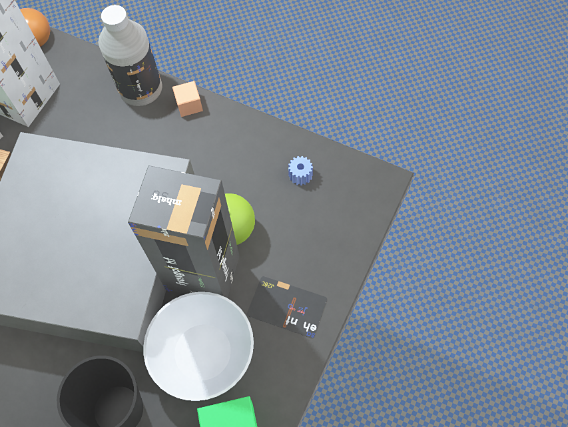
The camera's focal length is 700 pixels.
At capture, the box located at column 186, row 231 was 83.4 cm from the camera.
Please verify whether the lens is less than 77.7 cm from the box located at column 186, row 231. no
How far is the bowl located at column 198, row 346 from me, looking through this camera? around 102.9 cm
